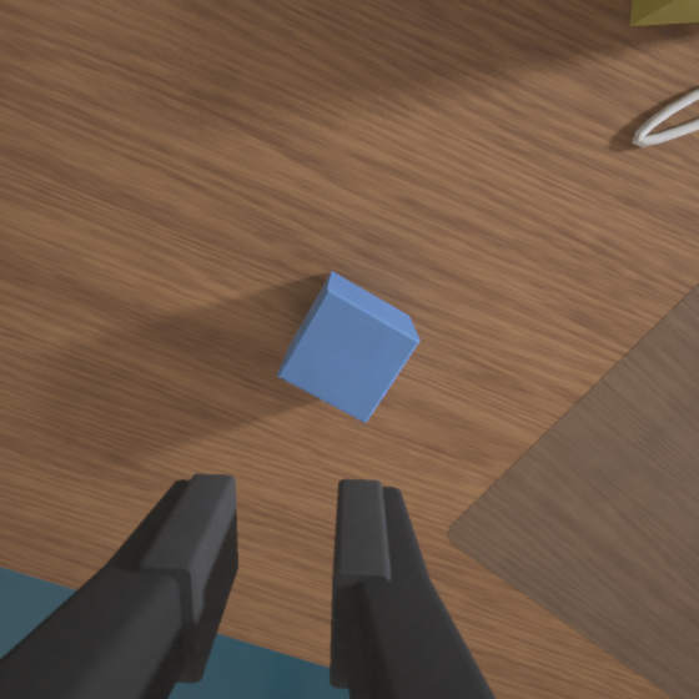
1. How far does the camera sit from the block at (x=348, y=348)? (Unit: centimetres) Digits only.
18.6
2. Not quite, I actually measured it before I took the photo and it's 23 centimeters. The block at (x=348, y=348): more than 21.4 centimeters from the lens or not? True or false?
True
